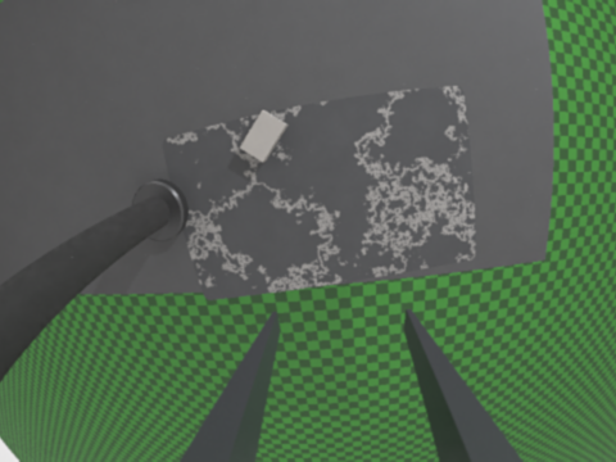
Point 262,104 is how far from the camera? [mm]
about 408 millimeters

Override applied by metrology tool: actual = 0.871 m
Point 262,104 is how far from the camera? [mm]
871 millimeters

